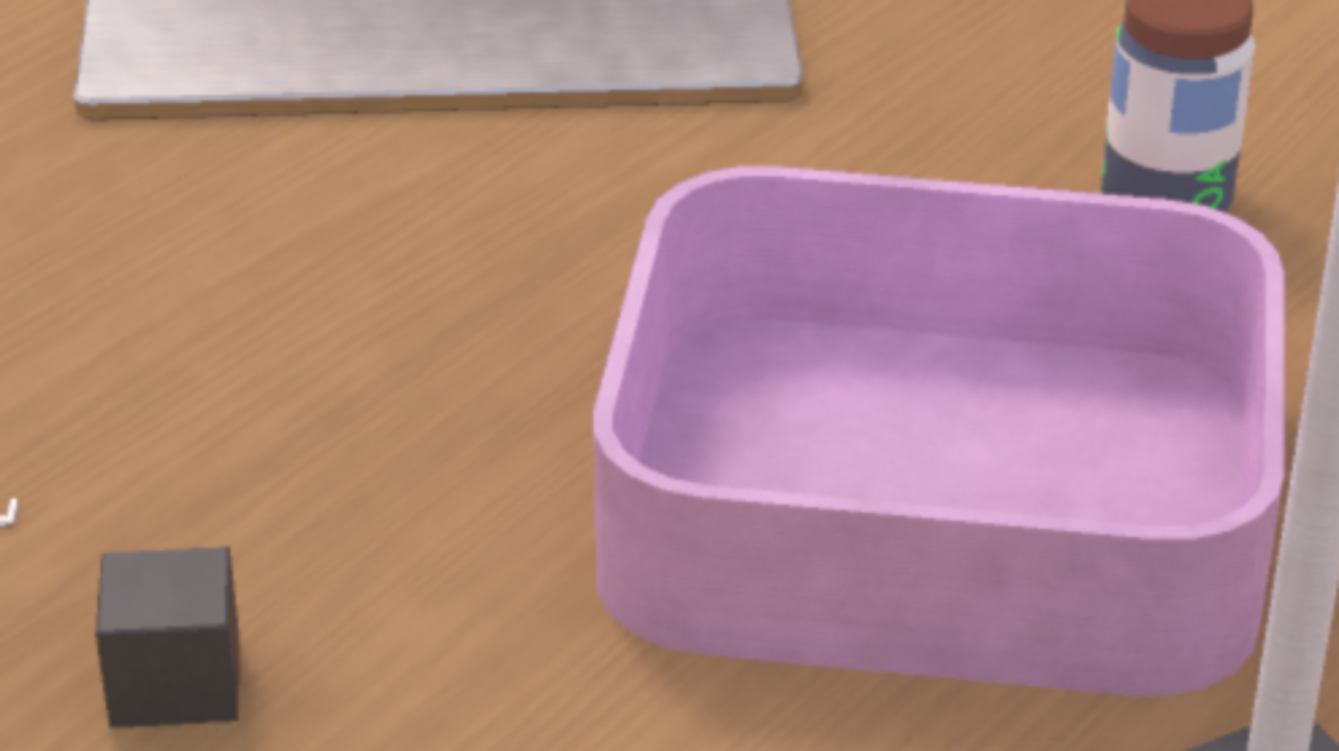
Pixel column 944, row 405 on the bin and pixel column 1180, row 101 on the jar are 185 mm apart.
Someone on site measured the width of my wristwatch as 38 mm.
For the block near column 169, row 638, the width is 50 mm.
